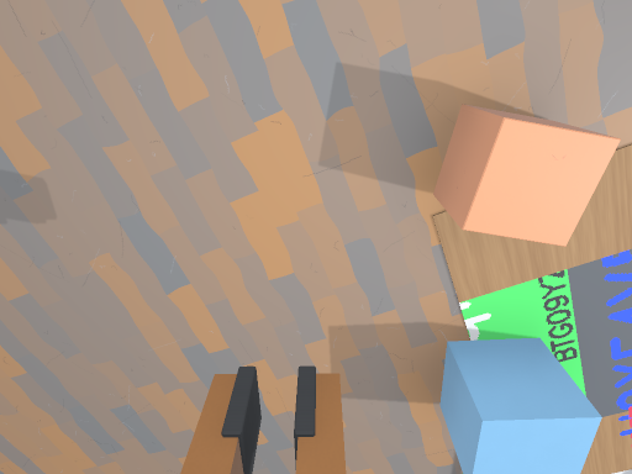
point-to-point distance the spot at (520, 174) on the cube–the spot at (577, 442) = 13.5 cm.
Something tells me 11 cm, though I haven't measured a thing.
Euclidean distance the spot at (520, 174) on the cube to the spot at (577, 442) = 13.5 cm.
